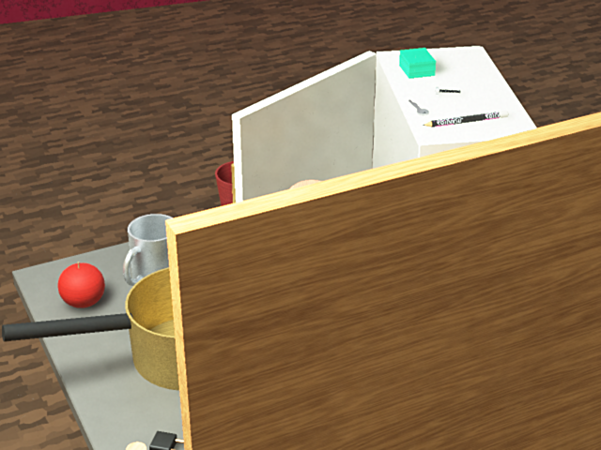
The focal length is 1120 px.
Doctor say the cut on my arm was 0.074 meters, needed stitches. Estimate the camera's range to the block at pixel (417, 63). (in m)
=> Approximately 1.65 meters
